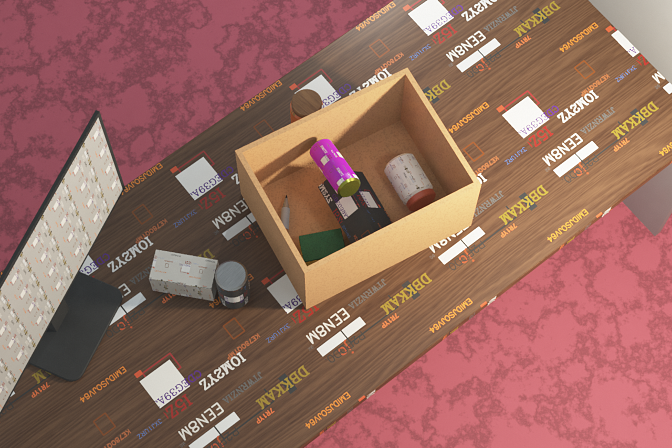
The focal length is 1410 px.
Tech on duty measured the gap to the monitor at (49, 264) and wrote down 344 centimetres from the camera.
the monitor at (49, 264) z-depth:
344 centimetres
